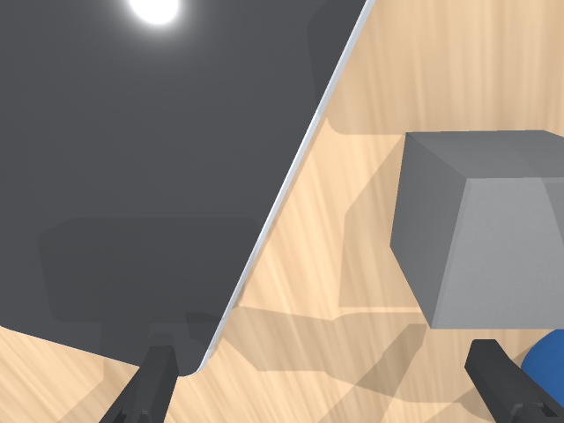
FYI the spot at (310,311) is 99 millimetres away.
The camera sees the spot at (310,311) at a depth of 99 millimetres.
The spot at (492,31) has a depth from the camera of 66 millimetres.
